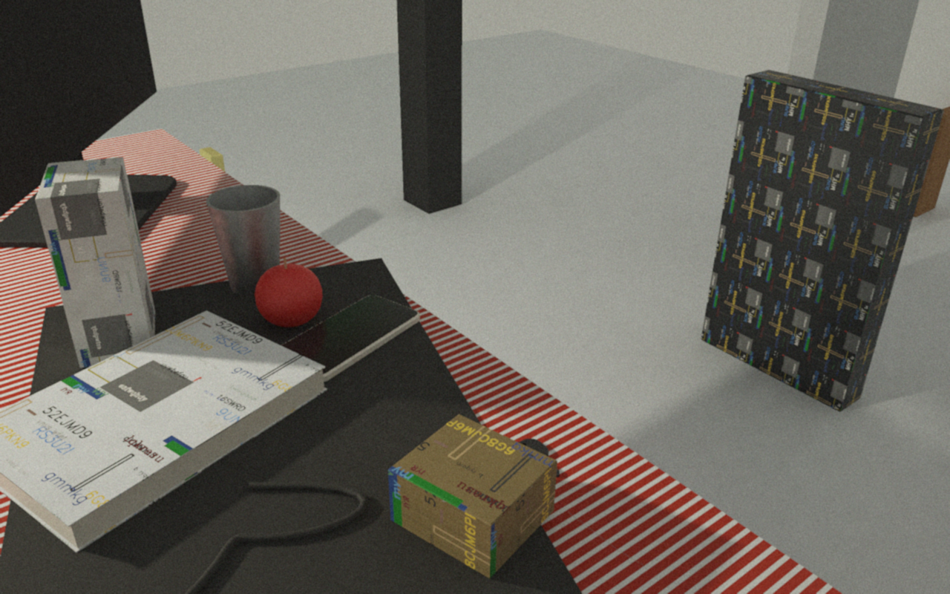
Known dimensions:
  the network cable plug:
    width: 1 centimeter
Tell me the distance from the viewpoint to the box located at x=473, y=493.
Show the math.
True size ≈ 10.1 cm
Endpoints: (409, 452), (536, 527)
Apparent size = √((536 − 409)² + (527 − 452)²) = 147 px
Focal length ≈ 820 px
Distance = focal length × true size / apparent size = 820 × 10.1 / 147 = 56.3 cm
